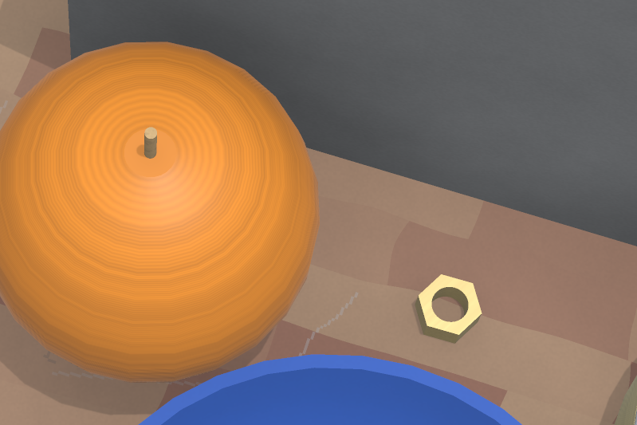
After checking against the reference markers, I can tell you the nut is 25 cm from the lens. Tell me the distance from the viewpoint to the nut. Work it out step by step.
Distance = 25.0 cm, as given
So the depth is 25.0 cm.
